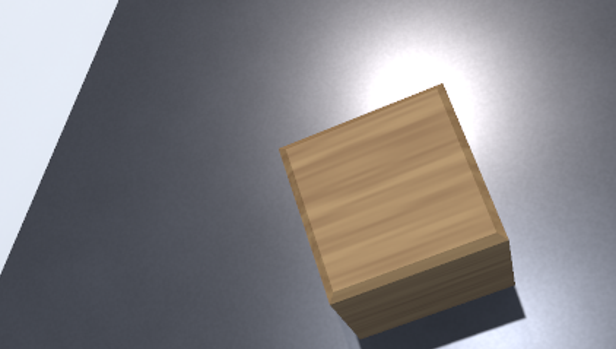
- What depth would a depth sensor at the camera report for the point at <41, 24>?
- approximately 0.234 metres
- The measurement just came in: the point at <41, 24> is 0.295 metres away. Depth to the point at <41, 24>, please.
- 0.295 metres
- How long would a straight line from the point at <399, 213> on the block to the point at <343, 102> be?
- approximately 0.063 metres
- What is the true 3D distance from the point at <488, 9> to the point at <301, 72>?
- approximately 0.051 metres
